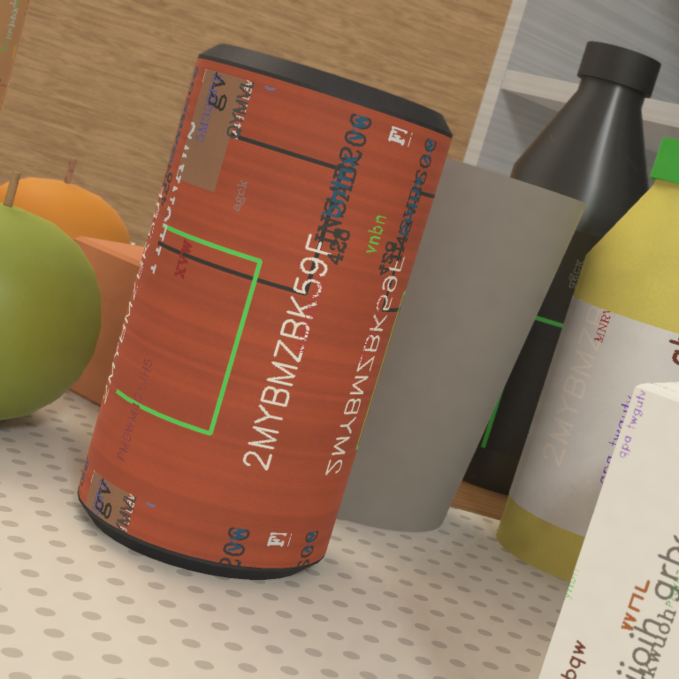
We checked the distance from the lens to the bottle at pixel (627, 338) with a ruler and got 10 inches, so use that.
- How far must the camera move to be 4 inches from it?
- 6 inches.
